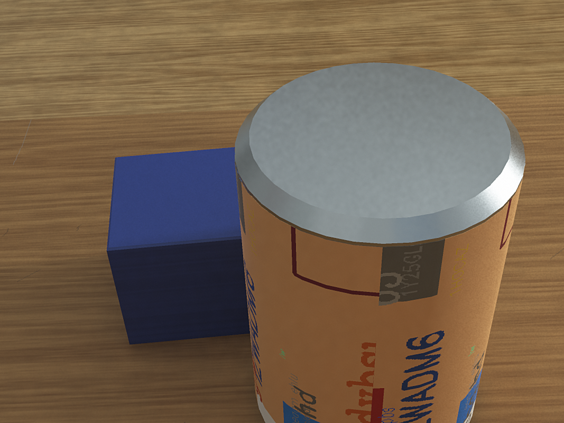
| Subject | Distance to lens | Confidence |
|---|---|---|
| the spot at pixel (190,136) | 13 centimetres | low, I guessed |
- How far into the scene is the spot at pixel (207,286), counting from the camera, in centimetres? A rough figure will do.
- The spot at pixel (207,286) sits about 28 centimetres away.
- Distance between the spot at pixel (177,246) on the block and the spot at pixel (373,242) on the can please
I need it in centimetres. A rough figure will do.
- Roughly 10 centimetres in a straight line.
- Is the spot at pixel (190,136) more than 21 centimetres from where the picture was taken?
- Yes.
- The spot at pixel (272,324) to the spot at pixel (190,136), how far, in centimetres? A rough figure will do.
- ~19 centimetres
